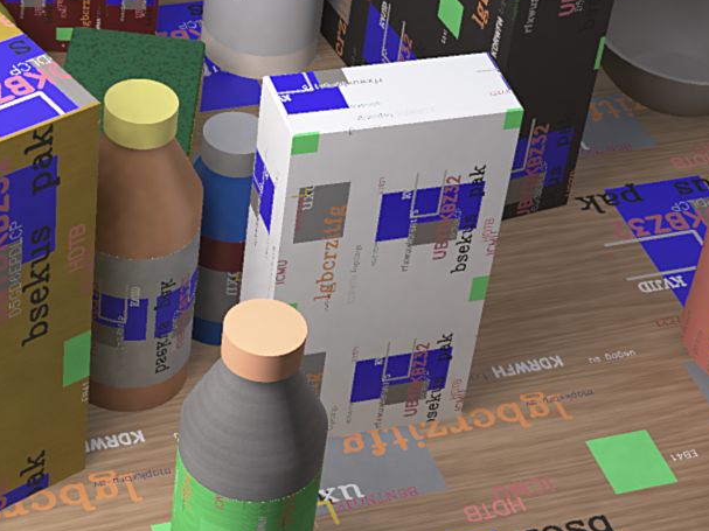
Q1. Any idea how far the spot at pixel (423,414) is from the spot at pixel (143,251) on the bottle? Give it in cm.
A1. ~16 centimetres

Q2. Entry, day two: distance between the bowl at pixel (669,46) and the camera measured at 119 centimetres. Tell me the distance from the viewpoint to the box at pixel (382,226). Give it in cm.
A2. It's 86 centimetres away.

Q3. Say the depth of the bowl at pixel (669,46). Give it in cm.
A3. The camera is 119 centimetres from the bowl at pixel (669,46).

